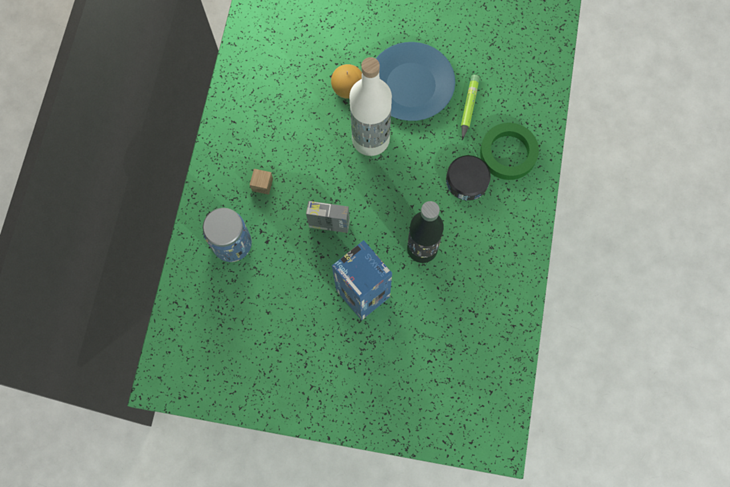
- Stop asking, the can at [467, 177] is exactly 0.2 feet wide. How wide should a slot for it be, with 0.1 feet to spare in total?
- 0.3 feet
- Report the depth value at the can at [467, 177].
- Around 3.8 feet
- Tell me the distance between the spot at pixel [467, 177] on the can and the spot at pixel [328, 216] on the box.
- Around 0.7 feet
